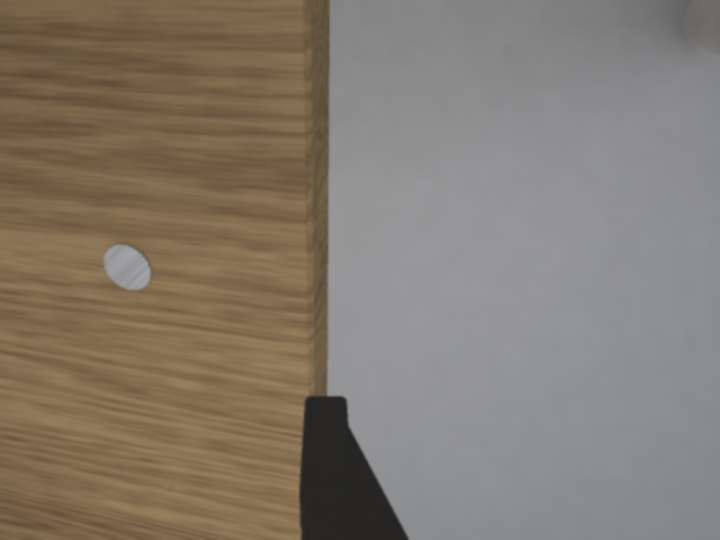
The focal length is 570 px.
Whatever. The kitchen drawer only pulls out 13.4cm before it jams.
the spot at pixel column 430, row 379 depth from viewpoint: 129.5cm
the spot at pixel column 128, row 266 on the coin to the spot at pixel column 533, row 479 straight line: 135.6cm
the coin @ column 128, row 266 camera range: 21.7cm
